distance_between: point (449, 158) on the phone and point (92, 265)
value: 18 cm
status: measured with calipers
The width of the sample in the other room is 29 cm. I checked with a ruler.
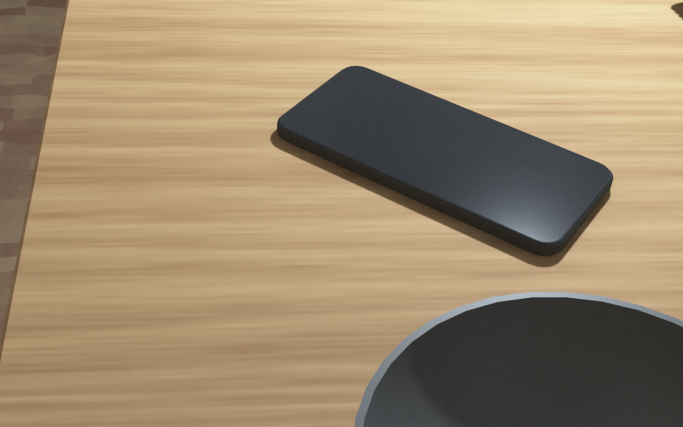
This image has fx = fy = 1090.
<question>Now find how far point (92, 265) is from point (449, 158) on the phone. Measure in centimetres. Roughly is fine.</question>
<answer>18</answer>
